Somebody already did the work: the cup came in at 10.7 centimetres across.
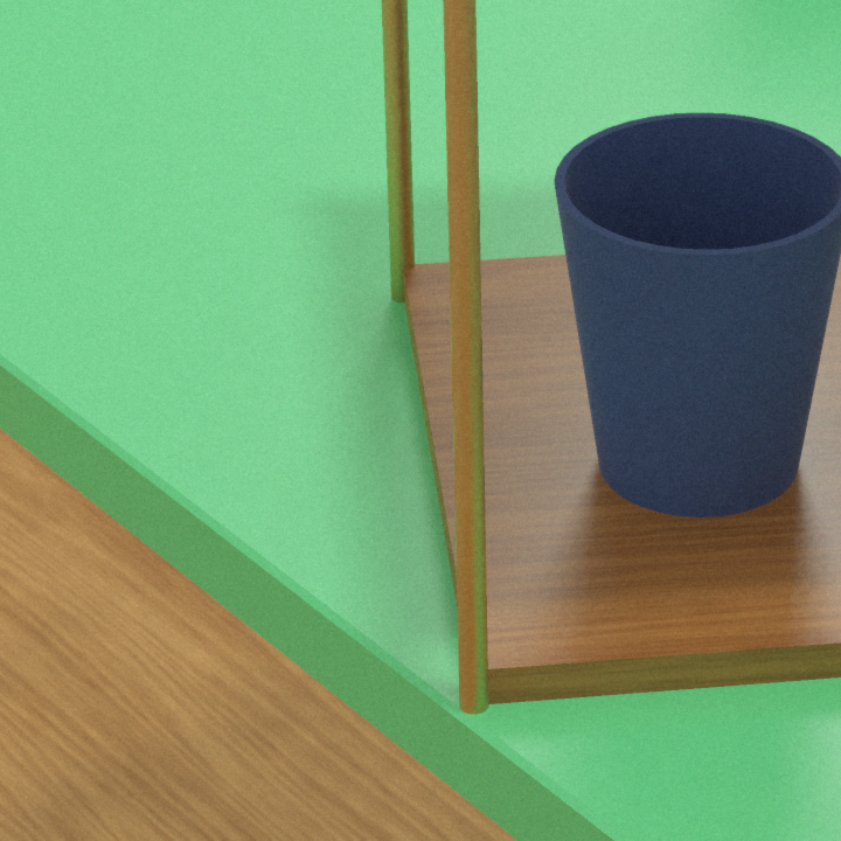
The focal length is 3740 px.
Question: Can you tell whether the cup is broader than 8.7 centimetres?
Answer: yes

